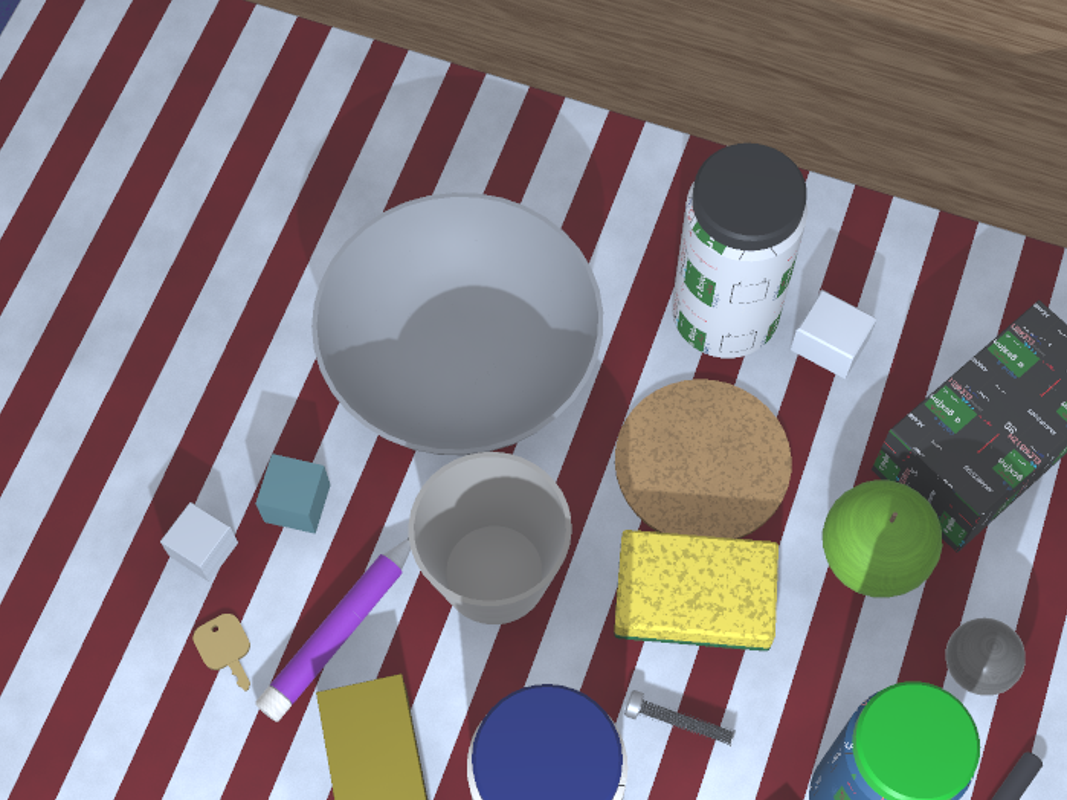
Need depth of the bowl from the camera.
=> 1.056m.
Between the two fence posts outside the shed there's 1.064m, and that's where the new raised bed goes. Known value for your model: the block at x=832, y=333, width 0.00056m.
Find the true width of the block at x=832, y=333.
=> About 0.04m, going by the photo. Is 0.00056m a typo?
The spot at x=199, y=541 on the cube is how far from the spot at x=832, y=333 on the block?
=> 0.391m.
